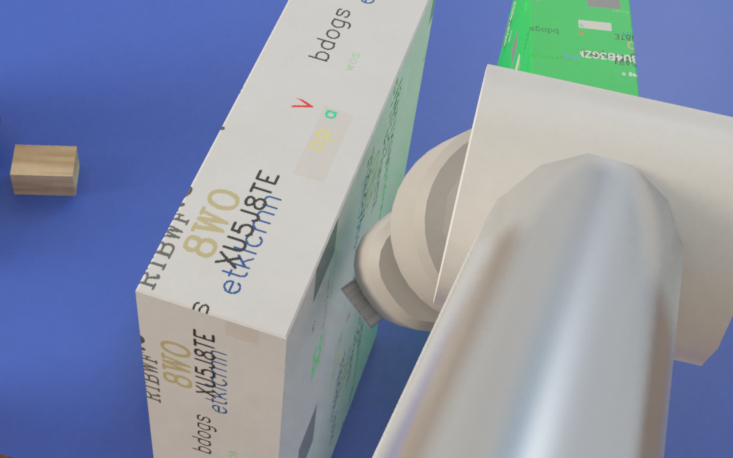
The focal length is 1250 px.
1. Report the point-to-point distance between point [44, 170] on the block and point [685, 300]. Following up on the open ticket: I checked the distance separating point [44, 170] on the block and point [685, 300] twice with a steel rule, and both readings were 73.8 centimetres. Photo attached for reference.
73.8 centimetres
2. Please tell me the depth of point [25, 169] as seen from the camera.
101.2 centimetres
